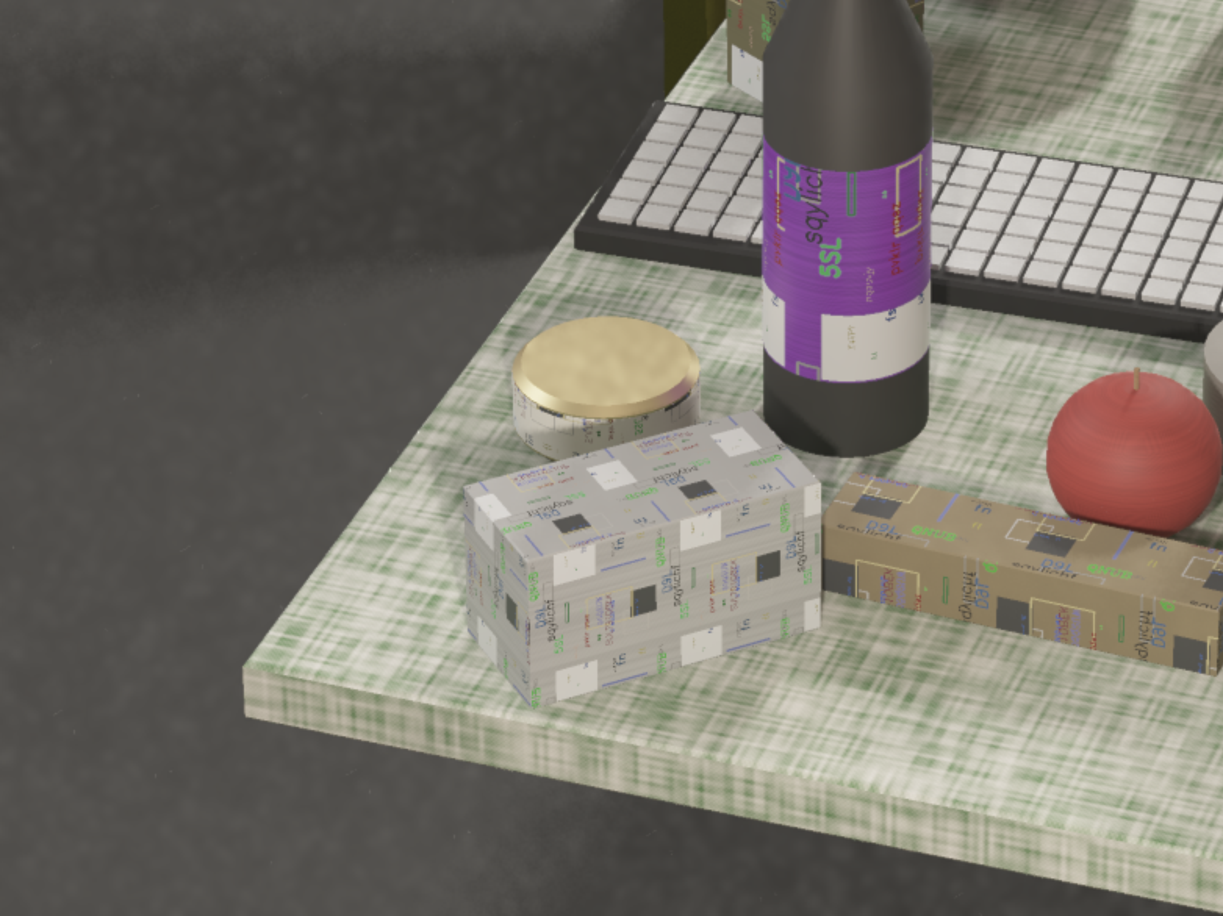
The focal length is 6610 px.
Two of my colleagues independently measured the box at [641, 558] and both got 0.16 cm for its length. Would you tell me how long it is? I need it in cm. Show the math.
0.16 cm can't be right, so I'll go by the picture.
Depth ≈ 284.9 cm
Edge pixels: (466, 606), (820, 512)
Size in the image = sqrt((820 - 466)^2 + (606 - 512)^2) = 366 px
Actual size = depth * size in the image / focal length = 284.9 * 366 / 6610 = 15.8 cm
